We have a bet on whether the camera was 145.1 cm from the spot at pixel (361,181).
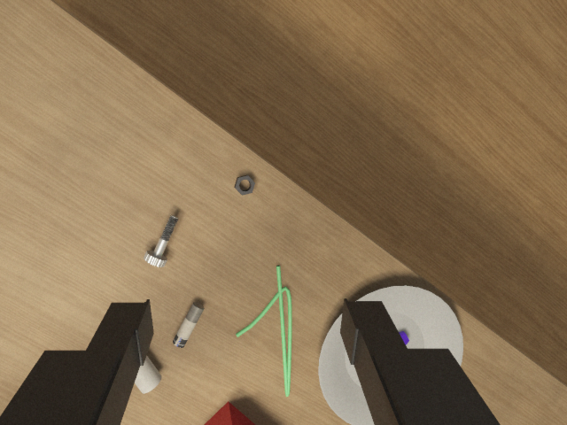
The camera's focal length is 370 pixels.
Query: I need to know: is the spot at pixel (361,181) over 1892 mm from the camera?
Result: No.
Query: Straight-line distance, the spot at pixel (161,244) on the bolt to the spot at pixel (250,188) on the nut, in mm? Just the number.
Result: 110
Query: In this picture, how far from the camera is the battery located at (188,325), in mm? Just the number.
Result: 399
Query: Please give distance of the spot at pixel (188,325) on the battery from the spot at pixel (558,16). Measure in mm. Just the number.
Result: 1582
